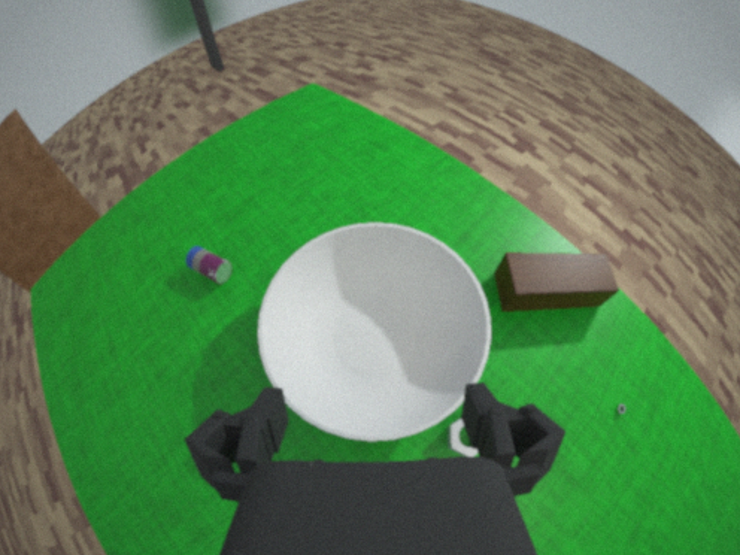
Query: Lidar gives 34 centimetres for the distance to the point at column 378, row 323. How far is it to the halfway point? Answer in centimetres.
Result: That comes to 17 centimetres.
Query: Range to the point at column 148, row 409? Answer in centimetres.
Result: The range from the camera to the point at column 148, row 409 is 29.6 centimetres.
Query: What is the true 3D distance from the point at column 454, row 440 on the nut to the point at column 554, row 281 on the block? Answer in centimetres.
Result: The 3D distance between the point at column 454, row 440 on the nut and the point at column 554, row 281 on the block comes to 19.6 centimetres.
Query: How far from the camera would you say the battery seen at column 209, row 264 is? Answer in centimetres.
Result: The camera is separated from the battery seen at column 209, row 264 by 35.4 centimetres.
